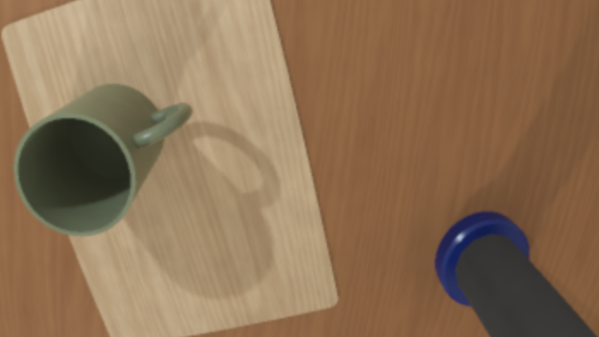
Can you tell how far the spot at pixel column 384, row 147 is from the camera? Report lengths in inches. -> 18 inches
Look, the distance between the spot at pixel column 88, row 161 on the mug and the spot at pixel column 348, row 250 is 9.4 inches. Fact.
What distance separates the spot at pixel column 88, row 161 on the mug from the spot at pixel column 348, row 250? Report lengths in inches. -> 9.4 inches
